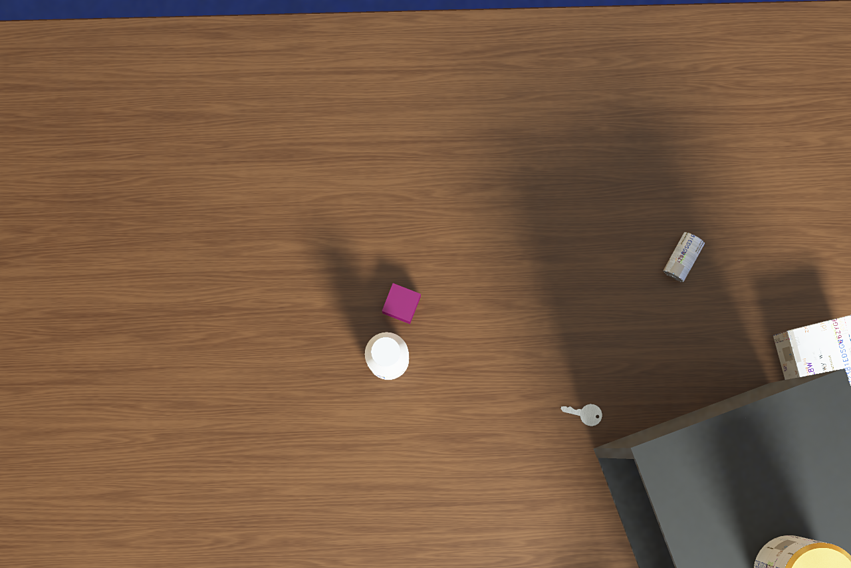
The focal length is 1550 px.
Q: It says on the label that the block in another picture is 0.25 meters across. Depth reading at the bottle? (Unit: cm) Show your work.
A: Actual size ≈ 4.6 cm
Edge pixels: (365, 356), (408, 356)
Size in pixels = 408 − 365 = 43 px
Depth = focal length × actual size / size in pixels = 1550 × 4.6 / 43 = 165.8 cm
